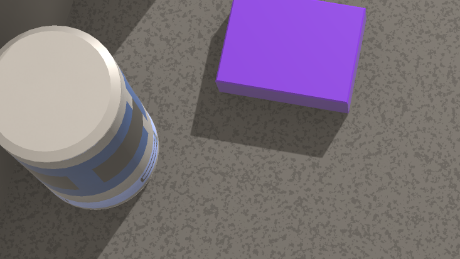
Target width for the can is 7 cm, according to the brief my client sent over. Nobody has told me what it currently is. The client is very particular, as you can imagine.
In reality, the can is 6 cm wide.
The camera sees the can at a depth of 65 cm.
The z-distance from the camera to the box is 76 cm.
